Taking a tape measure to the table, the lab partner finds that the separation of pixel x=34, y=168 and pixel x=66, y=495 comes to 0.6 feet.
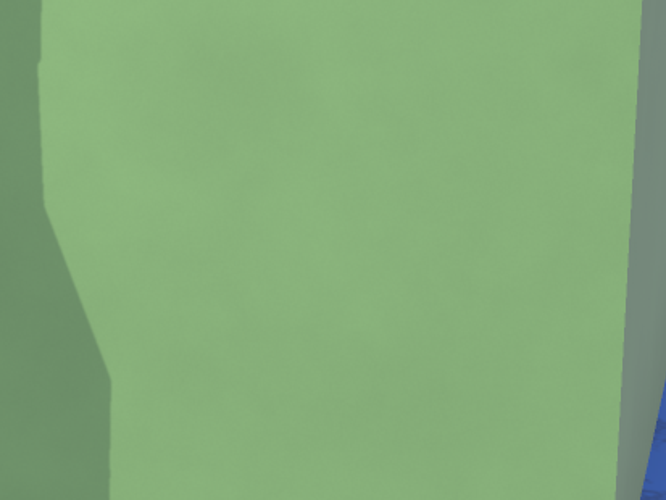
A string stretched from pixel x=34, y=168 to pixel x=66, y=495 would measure 0.6 feet.
